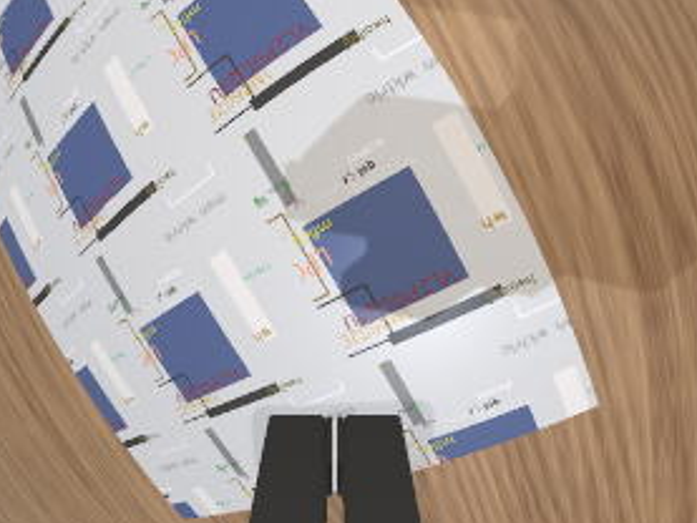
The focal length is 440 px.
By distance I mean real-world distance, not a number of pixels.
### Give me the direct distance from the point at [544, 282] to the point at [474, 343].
1.2 inches

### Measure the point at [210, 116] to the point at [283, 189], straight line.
1.4 inches

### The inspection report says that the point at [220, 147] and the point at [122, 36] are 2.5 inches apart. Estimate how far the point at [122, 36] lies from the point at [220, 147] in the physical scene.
2.5 inches

